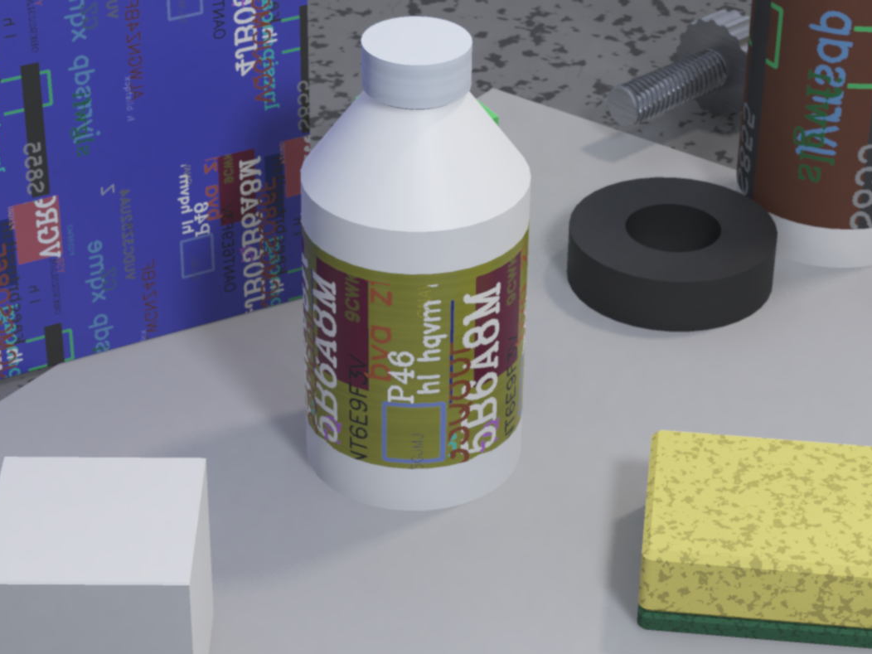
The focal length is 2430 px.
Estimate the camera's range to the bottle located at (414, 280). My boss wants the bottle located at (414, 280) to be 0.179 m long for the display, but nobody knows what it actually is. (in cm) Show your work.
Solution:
True span ≈ 14.3 cm
Opposite edges: (415, 16), (415, 510)
Span in the image = 510 - 16 = 494 px
Depth = focal length · true span / span in the image = 2430 · 14.3 / 494 = 70.3 cm
